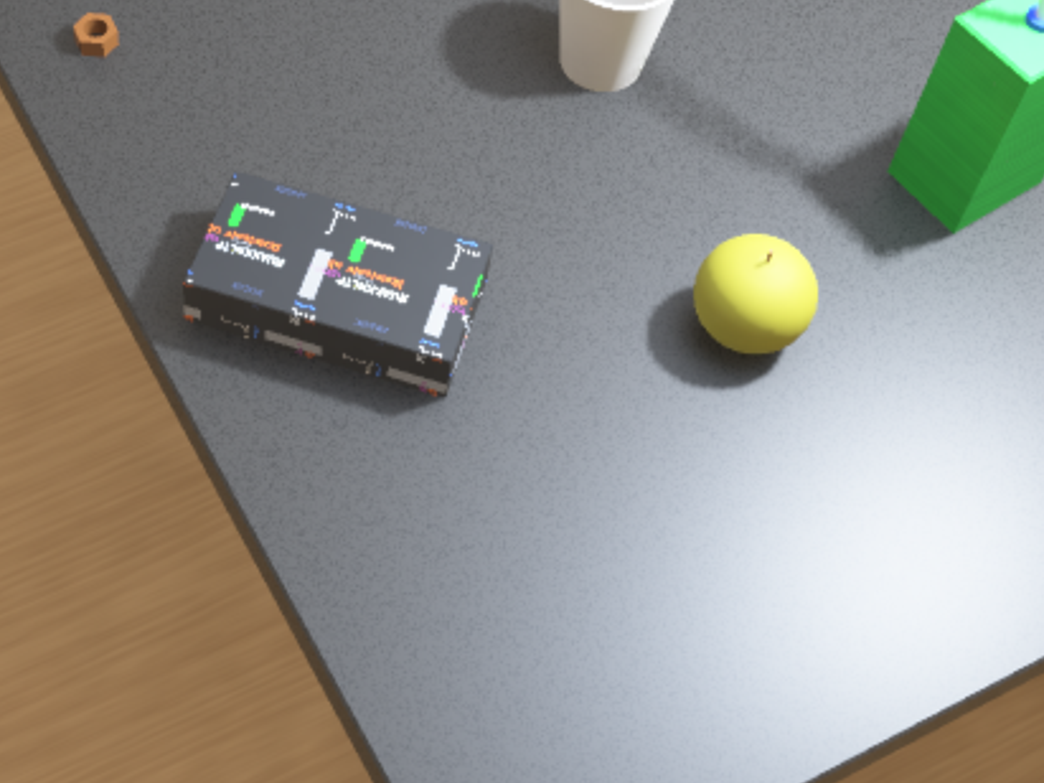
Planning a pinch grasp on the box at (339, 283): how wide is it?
9.4 centimeters.
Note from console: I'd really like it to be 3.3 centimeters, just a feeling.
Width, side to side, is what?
9.4 centimeters.
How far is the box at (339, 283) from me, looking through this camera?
106.4 centimeters.
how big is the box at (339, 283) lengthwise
16.1 centimeters.
